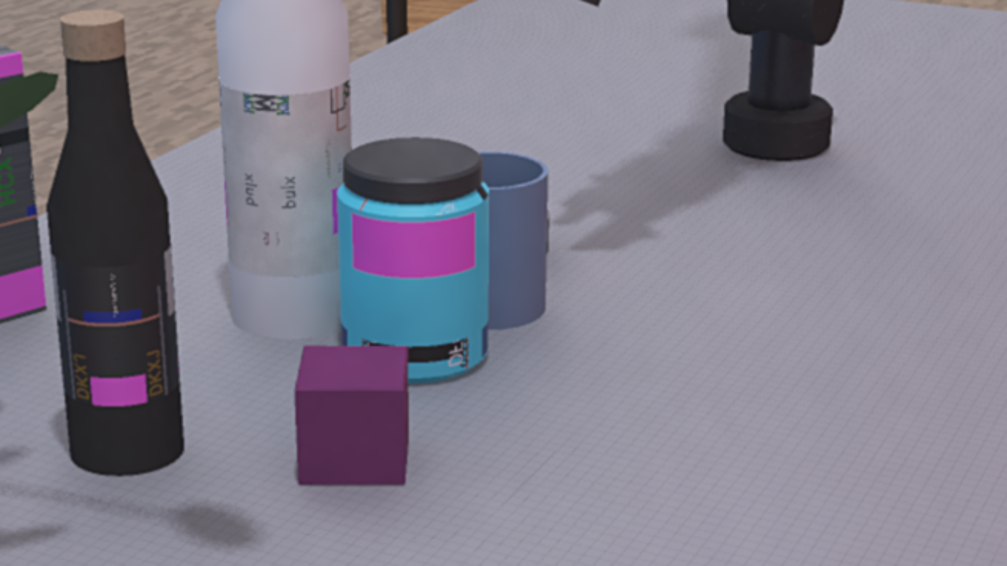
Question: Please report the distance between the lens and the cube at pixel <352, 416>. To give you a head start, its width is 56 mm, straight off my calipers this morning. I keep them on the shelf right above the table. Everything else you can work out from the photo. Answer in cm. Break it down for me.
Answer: Actual span = 5.6 cm (from the question)
Edges: (295, 416), (408, 416)
Apparent span = 408 - 295 = 113 px
Focal length: about 1960 px
Depth = focal length * actual span / apparent span = 1960 * 5.6 / 113 = 97.1 cm
